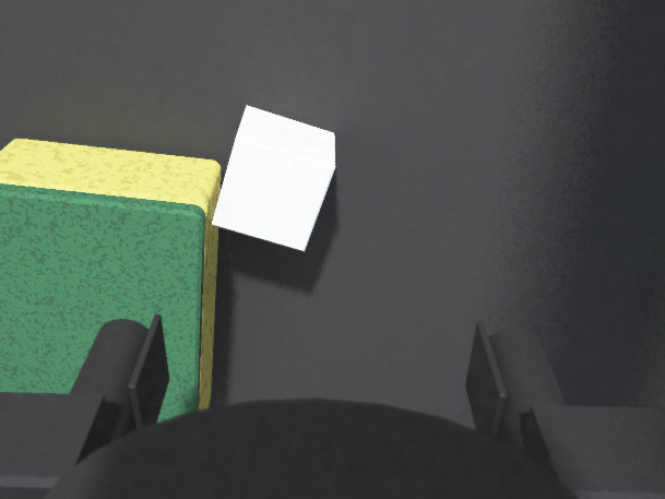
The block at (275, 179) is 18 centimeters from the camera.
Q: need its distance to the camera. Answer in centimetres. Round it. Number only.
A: 18
